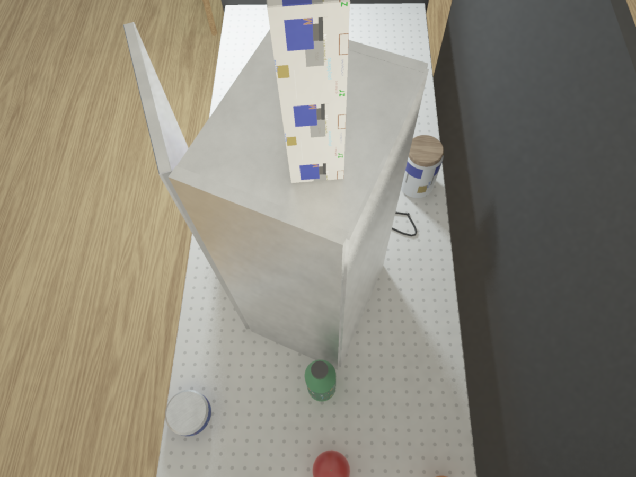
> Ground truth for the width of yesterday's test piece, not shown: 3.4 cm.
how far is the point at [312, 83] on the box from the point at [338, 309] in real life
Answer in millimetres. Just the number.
357
